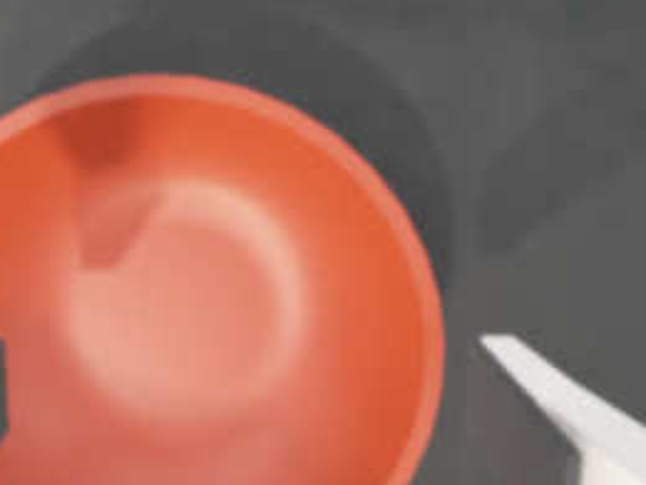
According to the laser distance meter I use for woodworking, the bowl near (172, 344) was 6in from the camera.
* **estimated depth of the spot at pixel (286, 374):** 6in
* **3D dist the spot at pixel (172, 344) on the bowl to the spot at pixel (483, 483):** 3in
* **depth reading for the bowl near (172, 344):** 6in
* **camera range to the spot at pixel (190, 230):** 6in
